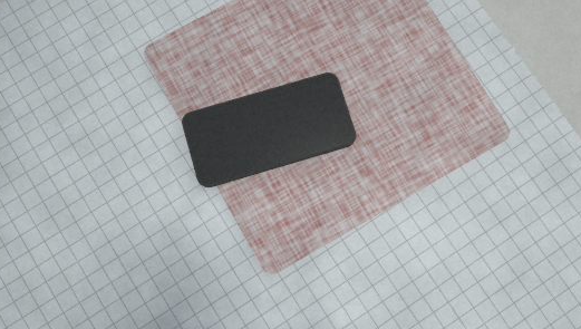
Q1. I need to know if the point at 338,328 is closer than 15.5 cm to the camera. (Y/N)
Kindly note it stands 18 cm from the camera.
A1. N.

